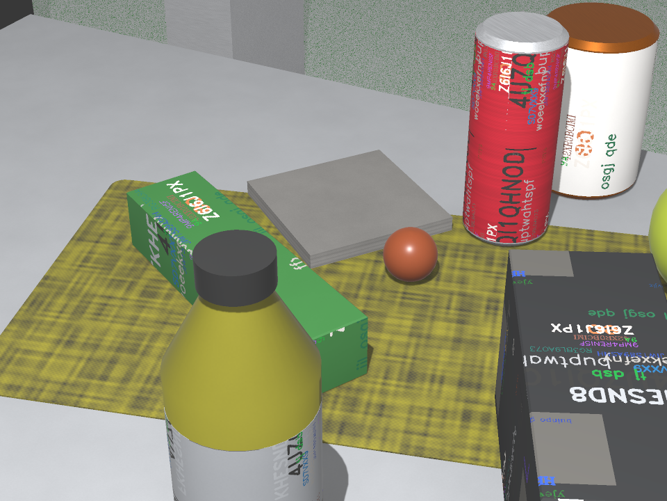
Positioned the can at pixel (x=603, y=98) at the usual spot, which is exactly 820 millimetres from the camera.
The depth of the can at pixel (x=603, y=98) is 820 millimetres.
